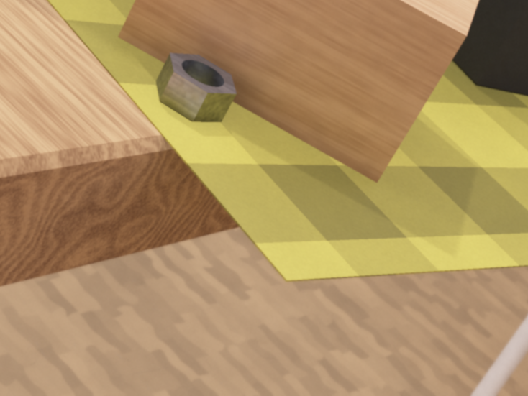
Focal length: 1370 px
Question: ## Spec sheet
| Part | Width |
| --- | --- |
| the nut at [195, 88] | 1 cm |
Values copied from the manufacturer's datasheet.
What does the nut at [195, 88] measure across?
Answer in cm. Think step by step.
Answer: Physical size = 1.0 cm (your figure)
Answer: 1.0 cm
